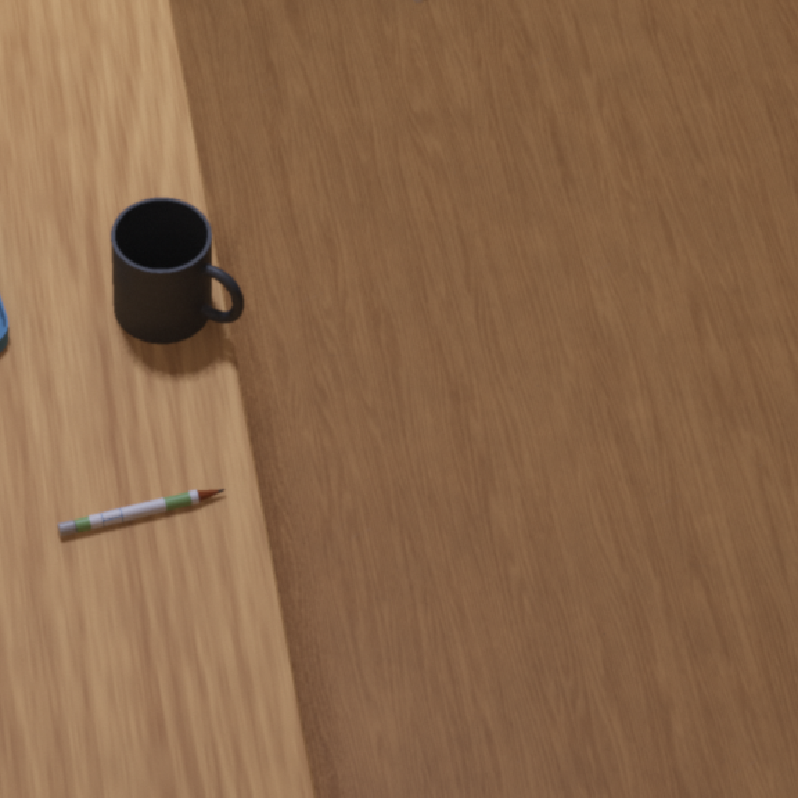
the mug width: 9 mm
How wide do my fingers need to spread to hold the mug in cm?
9 mm can't be right. It looks like about 9 cm.

